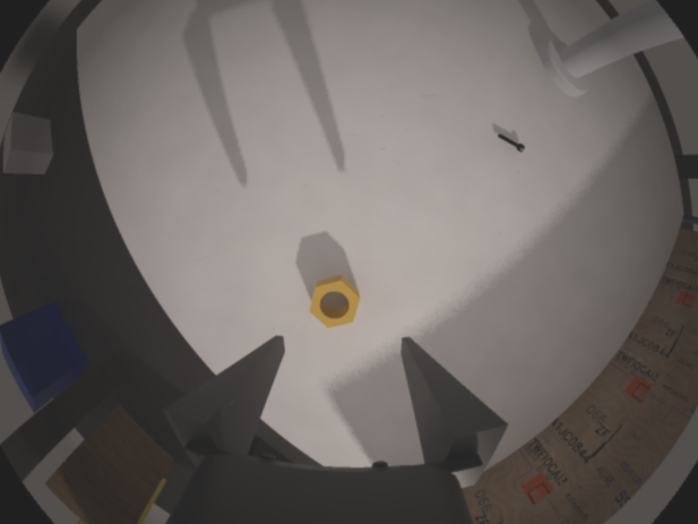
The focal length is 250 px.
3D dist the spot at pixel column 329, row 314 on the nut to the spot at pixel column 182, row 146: 22.5 cm
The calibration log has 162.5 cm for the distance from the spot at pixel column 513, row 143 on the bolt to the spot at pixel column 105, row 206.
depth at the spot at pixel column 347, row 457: 26.8 cm
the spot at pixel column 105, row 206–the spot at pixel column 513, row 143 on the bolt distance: 162.5 cm
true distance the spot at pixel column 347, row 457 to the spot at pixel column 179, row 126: 45.4 cm
